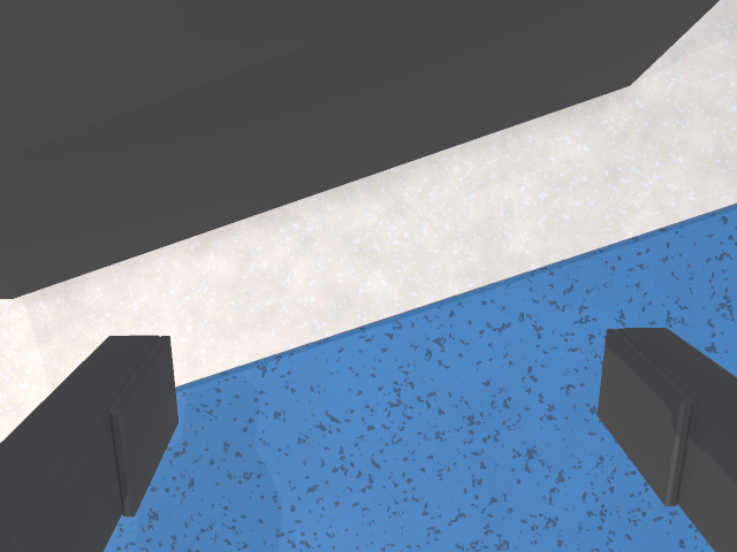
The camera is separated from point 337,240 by 1.116m.
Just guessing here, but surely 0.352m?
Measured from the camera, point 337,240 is 1.116m away.
